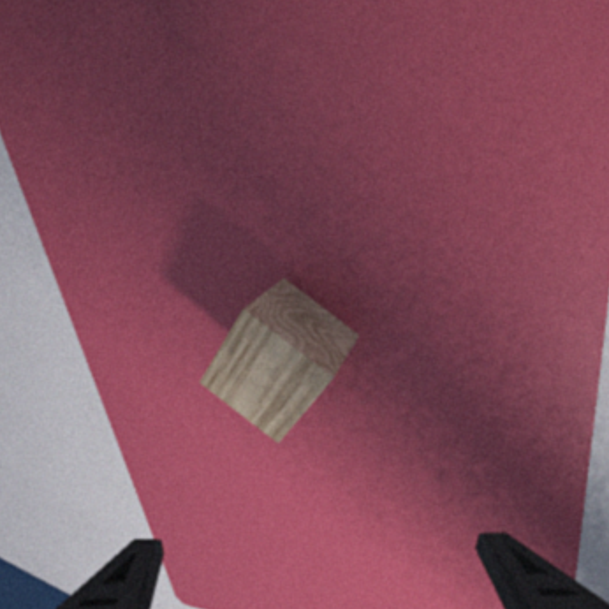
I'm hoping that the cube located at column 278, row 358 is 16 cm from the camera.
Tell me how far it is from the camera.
Approximately 20.4 cm.
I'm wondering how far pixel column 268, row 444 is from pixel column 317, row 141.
Approximately 17.6 cm.
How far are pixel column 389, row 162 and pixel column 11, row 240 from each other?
Approximately 24.5 cm.
